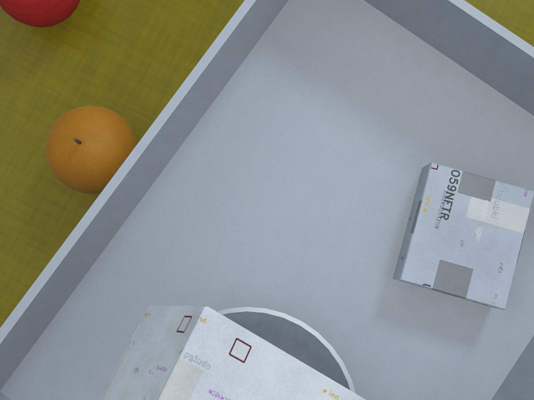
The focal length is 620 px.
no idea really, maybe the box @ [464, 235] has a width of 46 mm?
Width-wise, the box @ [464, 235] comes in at 77 mm.
